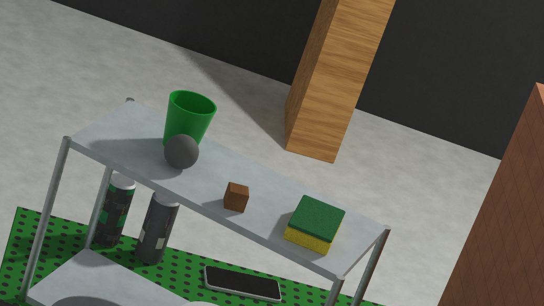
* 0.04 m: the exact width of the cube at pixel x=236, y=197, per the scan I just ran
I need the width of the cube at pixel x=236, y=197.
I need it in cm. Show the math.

Actual size ~ 4.0 cm (as stated)
No estimate is needed, so the answer is 4.0 cm.
